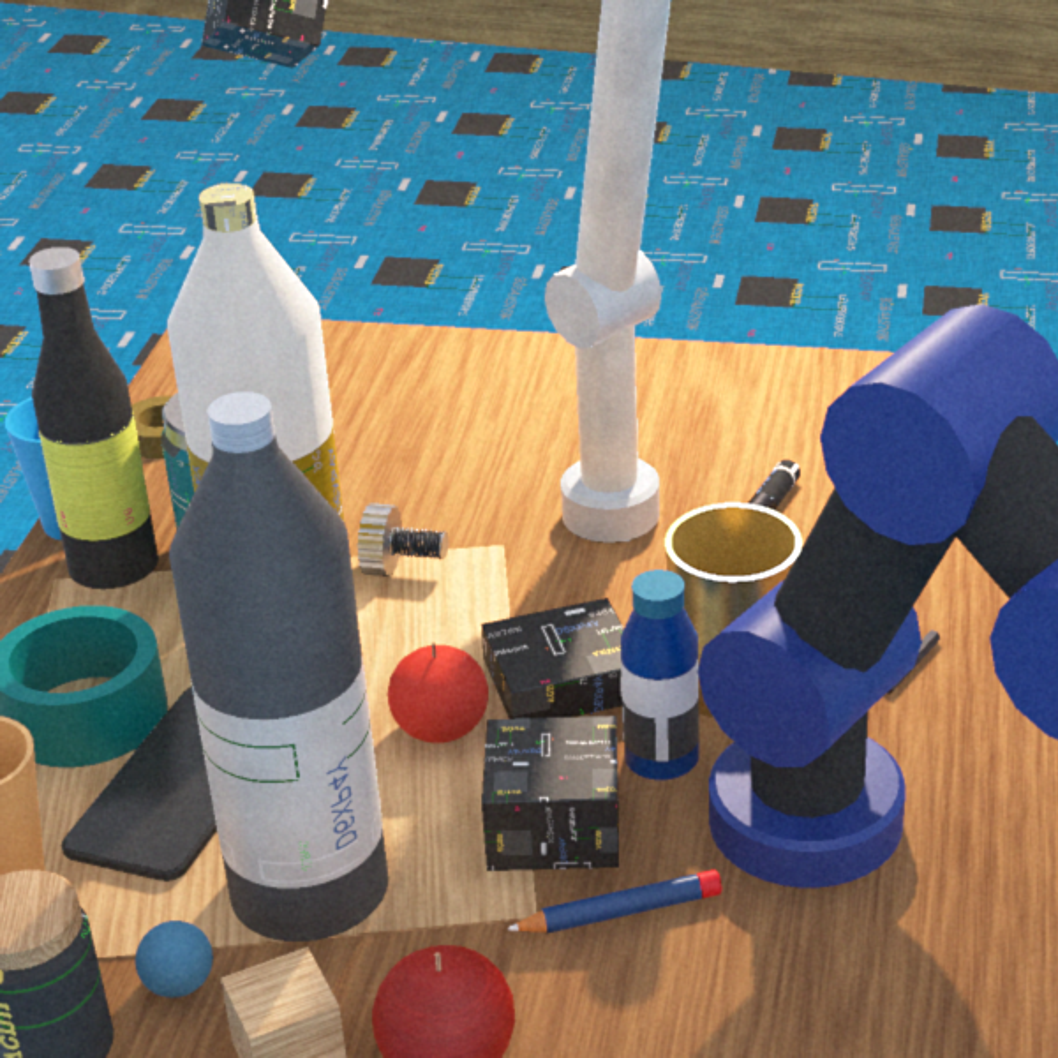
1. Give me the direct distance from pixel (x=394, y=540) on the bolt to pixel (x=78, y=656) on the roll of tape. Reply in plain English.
Going straight from pixel (x=394, y=540) on the bolt to pixel (x=78, y=656) on the roll of tape covers 21.6 cm.
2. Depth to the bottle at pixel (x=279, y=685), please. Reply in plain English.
Along the camera's viewing axis, the bottle at pixel (x=279, y=685) is 107.9 cm out.
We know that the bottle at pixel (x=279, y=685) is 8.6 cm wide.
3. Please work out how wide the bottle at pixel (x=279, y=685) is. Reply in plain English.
The bottle at pixel (x=279, y=685) has a width of 8.6 cm.
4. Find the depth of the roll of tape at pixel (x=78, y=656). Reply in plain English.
Seen from the camera, the roll of tape at pixel (x=78, y=656) lies at a depth of 137.3 cm.
